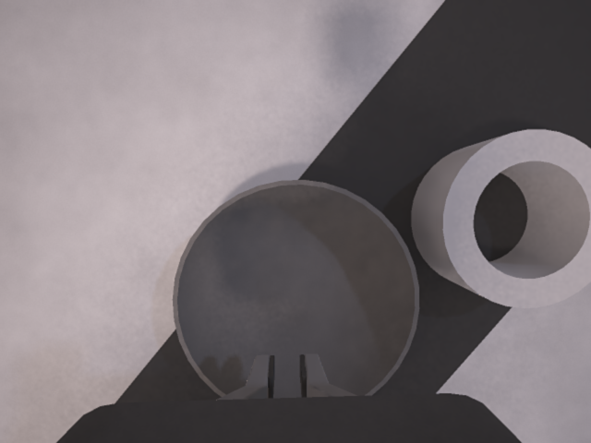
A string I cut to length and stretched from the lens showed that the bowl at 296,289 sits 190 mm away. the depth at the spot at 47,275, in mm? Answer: 191 mm
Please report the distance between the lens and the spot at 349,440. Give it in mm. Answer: 53 mm
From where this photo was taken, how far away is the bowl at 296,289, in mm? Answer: 190 mm
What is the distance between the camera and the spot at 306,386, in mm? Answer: 101 mm
